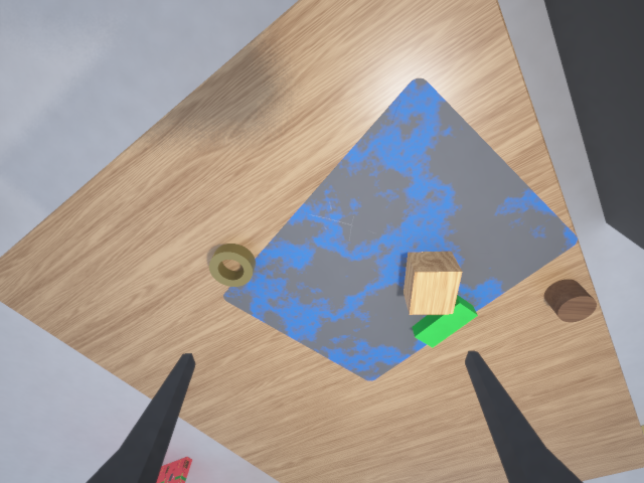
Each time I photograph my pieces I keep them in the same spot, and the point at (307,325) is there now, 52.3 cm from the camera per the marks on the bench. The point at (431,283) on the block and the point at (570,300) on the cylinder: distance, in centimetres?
About 18.9 cm.
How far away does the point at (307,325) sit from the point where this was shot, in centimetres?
52.3 cm.
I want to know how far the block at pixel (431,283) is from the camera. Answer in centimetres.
About 41.7 cm.
